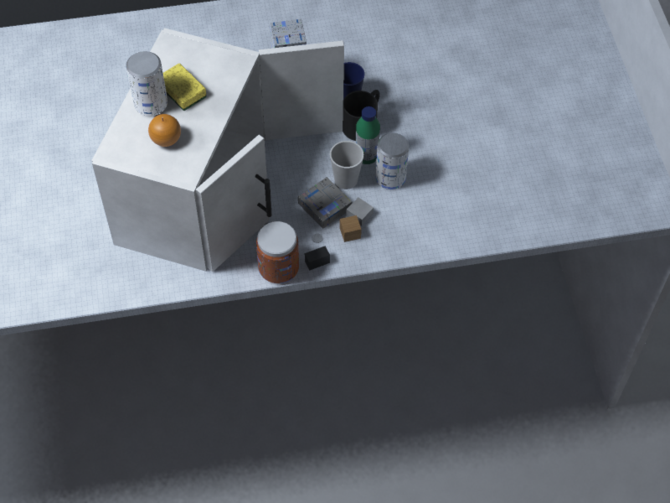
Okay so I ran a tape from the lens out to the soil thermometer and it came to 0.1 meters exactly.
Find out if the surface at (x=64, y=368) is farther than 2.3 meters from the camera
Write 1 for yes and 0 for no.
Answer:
1
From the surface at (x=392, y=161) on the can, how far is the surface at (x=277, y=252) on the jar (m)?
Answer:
Around 0.3 meters.
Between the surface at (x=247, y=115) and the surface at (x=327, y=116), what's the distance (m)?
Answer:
Around 0.2 meters.
